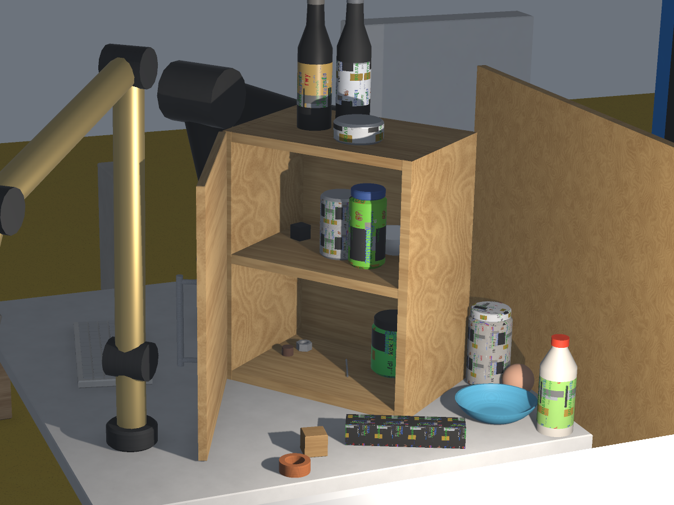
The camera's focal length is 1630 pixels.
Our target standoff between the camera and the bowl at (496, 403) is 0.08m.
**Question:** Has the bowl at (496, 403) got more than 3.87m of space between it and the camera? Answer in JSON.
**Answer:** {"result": false}

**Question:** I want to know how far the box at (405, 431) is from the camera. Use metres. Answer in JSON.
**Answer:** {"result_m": 2.64}

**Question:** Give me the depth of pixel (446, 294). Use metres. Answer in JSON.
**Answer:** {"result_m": 2.8}

